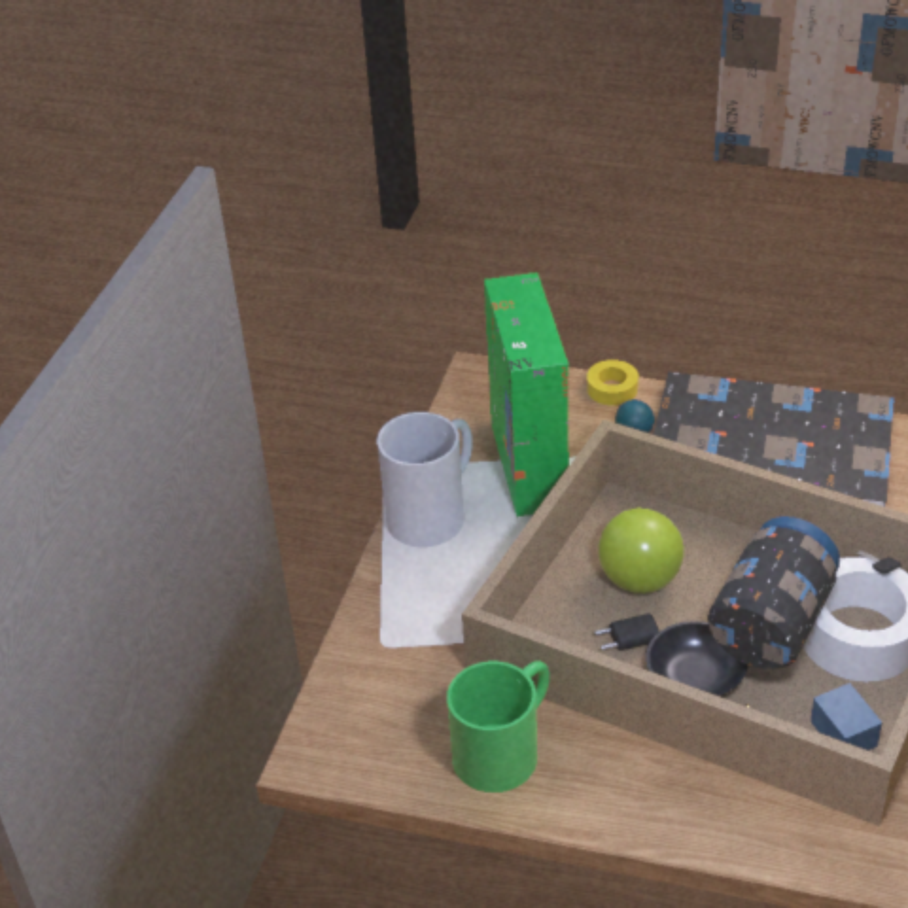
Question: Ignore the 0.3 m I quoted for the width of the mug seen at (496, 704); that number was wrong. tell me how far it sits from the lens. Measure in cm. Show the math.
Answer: Real size: about 7.2 cm
Opposite edges: (451, 727), (536, 727)
Size in pixels = 536 - 451 = 85 px
Focal length: about 1630 px
Depth = focal length * real size / size in pixels = 1630 * 7.2 / 85 = 138.1 cm
